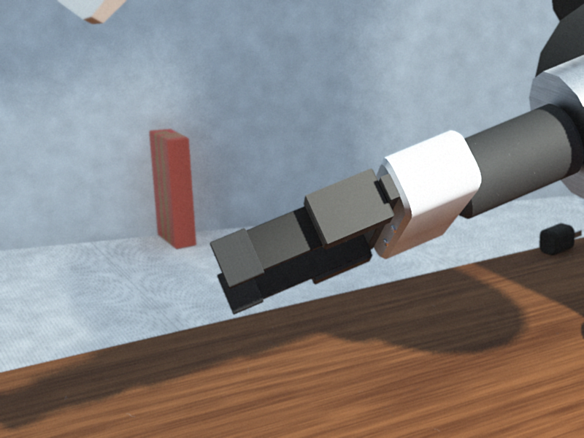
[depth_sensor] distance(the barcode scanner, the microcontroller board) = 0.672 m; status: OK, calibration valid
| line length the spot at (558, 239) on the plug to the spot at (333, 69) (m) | 2.095 |
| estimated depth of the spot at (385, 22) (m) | 3.023 |
